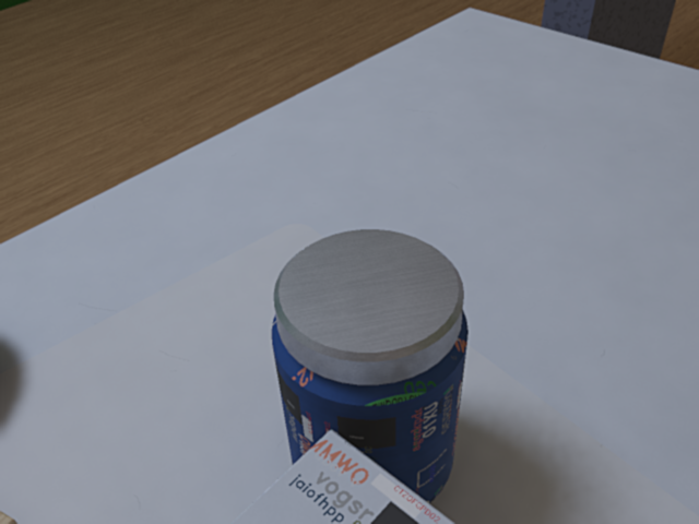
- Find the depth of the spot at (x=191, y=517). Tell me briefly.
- It's about 10.7 inches away.
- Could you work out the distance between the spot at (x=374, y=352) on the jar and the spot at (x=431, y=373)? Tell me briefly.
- Estimated: 1 inch.
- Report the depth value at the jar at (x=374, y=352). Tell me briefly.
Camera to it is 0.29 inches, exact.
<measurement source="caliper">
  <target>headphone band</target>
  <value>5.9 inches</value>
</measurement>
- Roughly 8 inches. The 0.29 inches figure must have the wrong number or unit.
